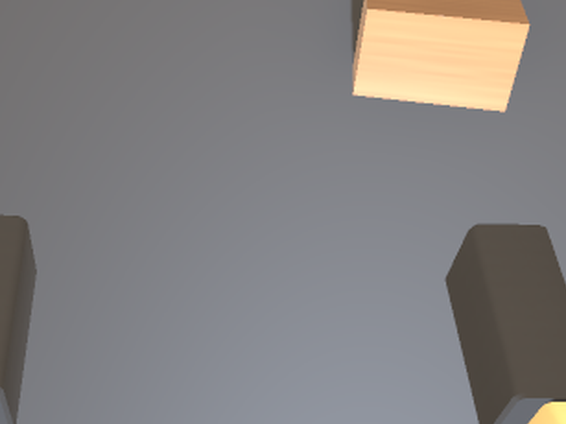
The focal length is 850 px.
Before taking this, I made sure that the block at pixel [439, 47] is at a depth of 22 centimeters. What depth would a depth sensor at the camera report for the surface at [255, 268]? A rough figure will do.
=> The depth is 29 centimeters.
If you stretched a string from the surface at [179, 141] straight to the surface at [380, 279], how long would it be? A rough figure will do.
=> 8 centimeters
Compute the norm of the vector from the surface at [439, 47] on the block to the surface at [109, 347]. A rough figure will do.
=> It comes to 17 centimeters.
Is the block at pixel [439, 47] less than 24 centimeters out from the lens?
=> Yes
